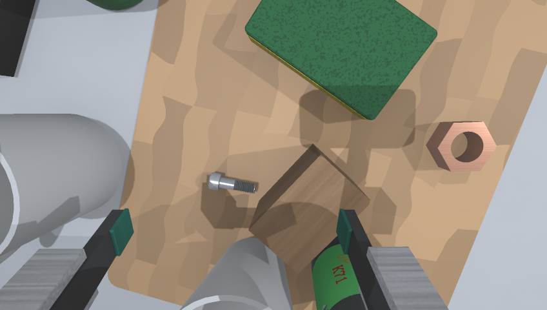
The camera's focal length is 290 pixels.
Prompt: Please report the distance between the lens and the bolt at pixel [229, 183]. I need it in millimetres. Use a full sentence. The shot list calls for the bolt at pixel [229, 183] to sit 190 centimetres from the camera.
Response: The distance between the lens and the bolt at pixel [229, 183] is 207 mm.

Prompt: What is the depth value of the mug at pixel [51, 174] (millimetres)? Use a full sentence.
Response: Relative to the camera, the mug at pixel [51, 174] sits at a depth of 157 mm.

